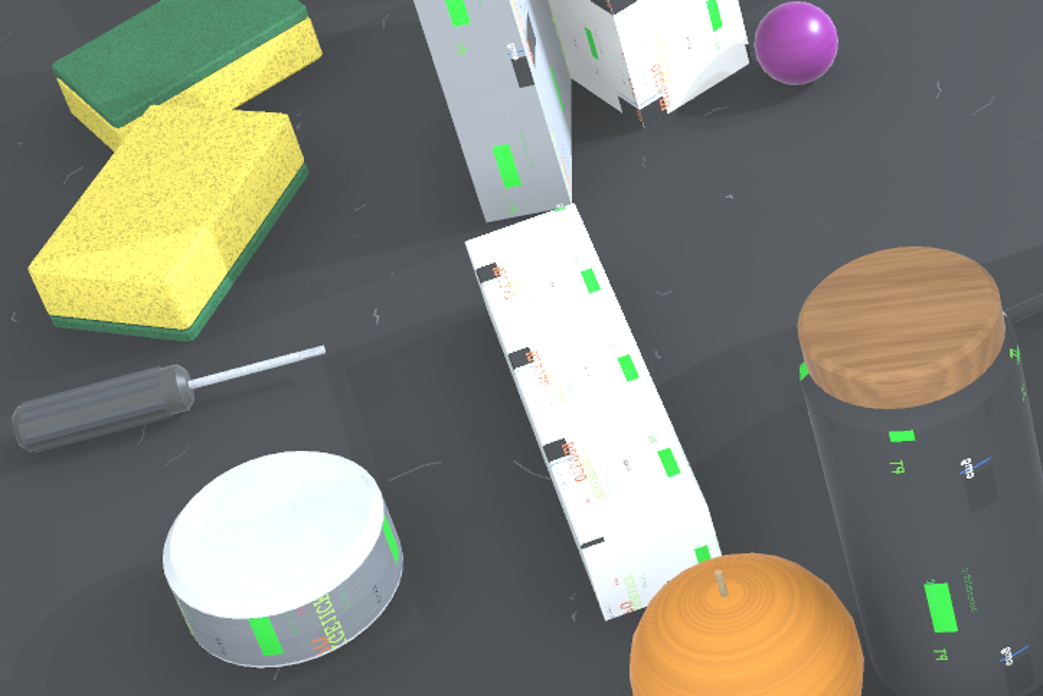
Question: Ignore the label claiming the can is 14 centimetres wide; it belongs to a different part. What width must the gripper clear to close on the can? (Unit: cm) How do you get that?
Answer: Distance ≈ 108.4 cm
Opposite edges: (179, 605), (387, 512)
Apparent size = √((387 - 179)² + (605 - 512)²) = 228 px
Focal length ≈ 2990 px
Real size = distance · apparent size / focal length = 108.4 · 228 / 2990 = 8.3 cm
